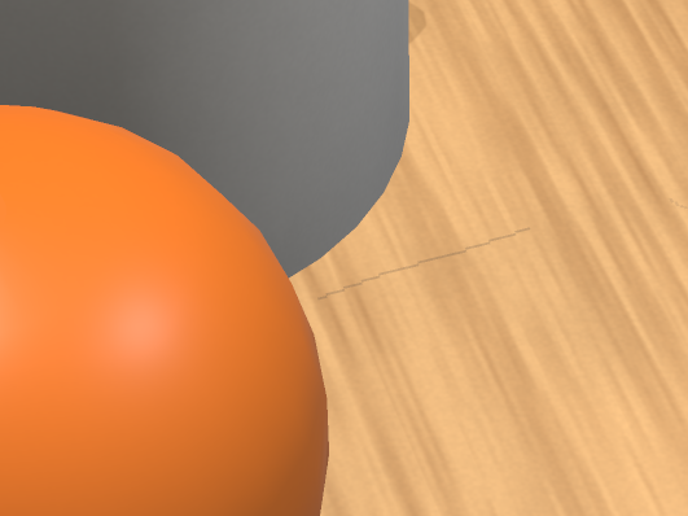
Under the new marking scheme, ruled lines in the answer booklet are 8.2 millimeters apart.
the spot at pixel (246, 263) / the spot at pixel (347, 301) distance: 69 millimeters.
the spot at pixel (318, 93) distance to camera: 343 millimeters.
